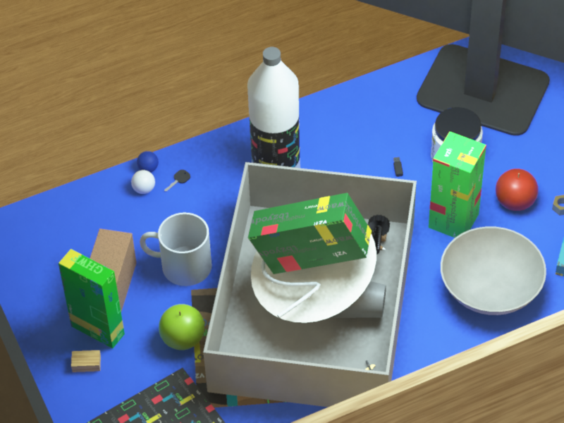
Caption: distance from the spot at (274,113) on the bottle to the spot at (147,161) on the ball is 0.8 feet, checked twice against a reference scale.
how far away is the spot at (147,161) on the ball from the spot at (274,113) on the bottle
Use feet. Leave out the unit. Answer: 0.8
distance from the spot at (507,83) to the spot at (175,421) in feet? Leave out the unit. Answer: 2.6
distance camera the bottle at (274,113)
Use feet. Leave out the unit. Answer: 8.3
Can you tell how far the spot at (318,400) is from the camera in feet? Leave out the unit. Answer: 7.9
